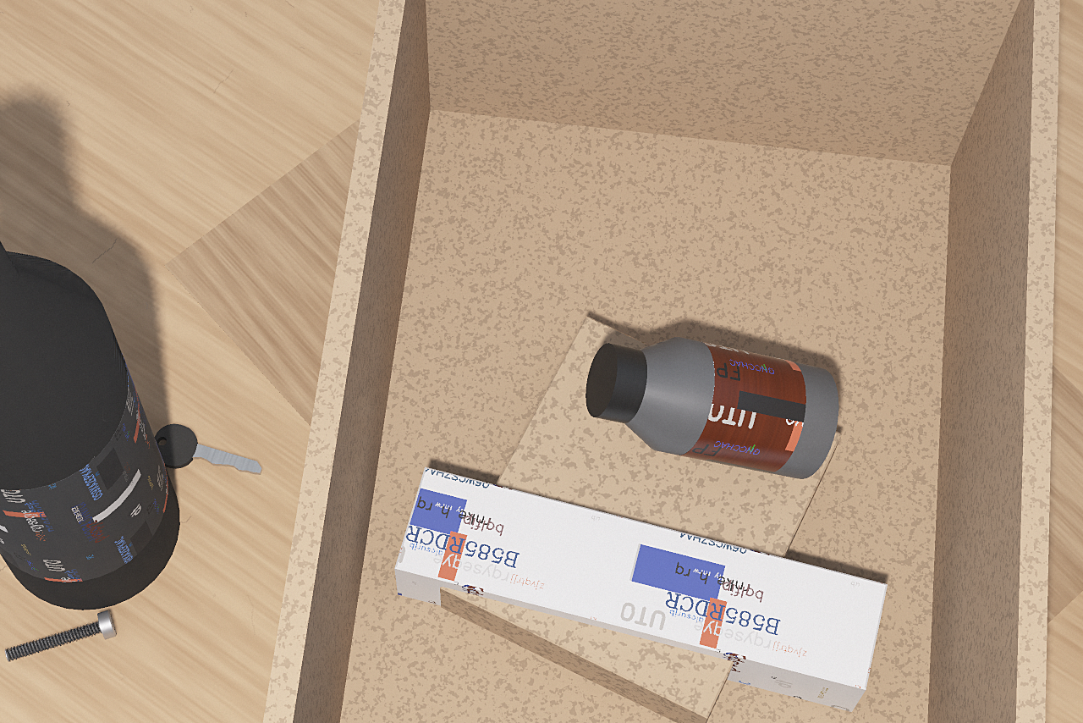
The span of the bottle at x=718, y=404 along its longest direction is 10 cm.
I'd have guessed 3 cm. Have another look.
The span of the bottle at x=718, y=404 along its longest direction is 10 cm.
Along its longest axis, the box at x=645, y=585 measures 19 cm.
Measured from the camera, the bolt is 91 cm away.
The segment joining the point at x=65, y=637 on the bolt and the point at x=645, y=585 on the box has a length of 24 cm.
